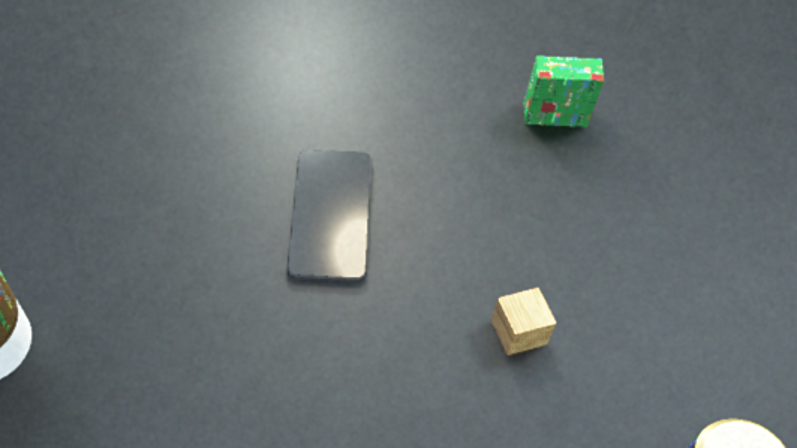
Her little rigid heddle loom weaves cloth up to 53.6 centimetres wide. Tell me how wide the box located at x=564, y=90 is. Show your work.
Distance ≈ 88.6 cm
Edges: (528, 90), (598, 93)
Span in the image = √((598 − 528)² + (93 − 90)²) = 70 px
Focal length ≈ 890 px
Actual span = distance × span in the image ÷ focal length = 88.6 × 70 ÷ 890 = 7.0 cm
